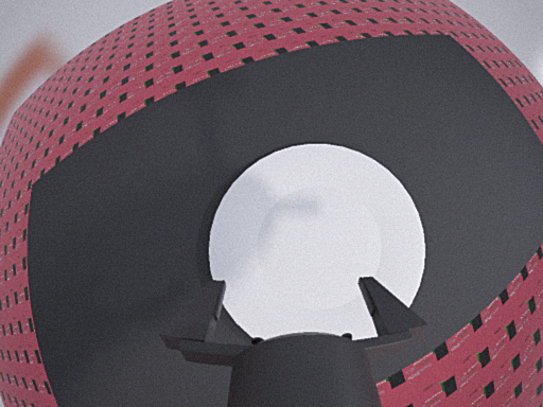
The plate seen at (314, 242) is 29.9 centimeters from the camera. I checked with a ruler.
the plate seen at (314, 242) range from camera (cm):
29.9
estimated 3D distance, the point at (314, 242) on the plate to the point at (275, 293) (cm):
8.3
